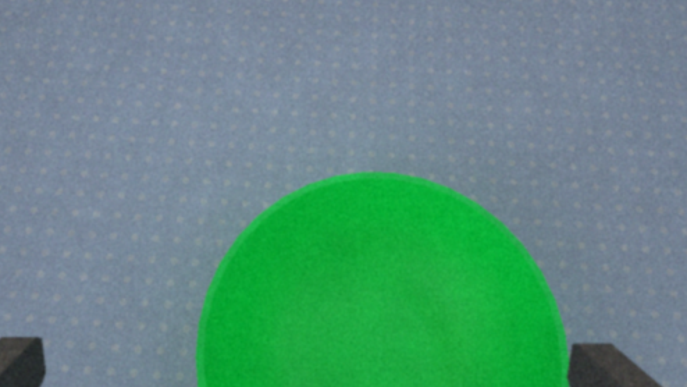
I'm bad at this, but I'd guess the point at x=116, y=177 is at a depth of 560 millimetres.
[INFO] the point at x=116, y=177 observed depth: 282 millimetres.
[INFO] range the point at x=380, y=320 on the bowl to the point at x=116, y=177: 153 millimetres.
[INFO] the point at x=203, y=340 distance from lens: 212 millimetres.
